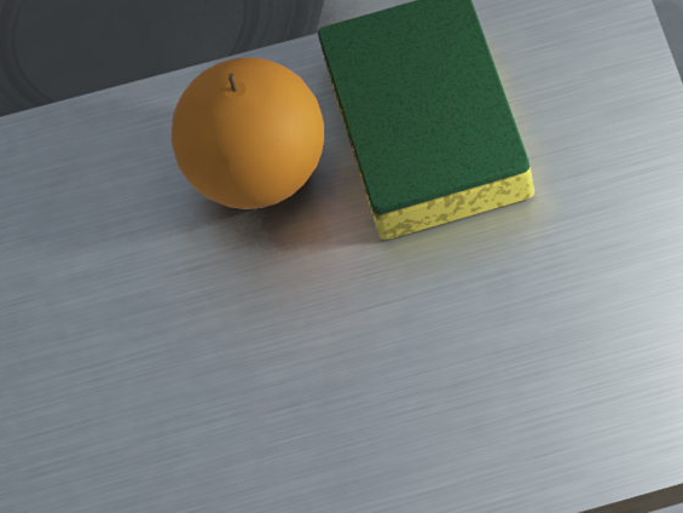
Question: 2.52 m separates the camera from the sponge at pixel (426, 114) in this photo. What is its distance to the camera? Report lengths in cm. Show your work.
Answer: Depth = 252.0 cm, as given
So the depth is 252.0 cm.
